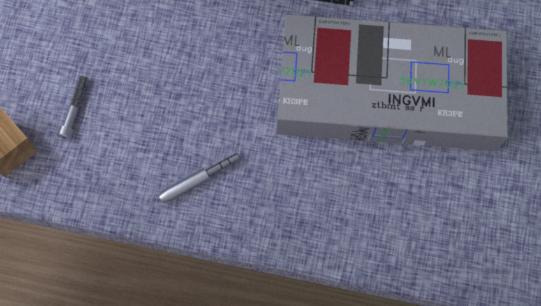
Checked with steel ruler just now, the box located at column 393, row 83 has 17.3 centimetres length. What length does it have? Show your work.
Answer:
Physical span = 17.3 cm, as given
No estimate is needed, so the answer is 17.3 cm.
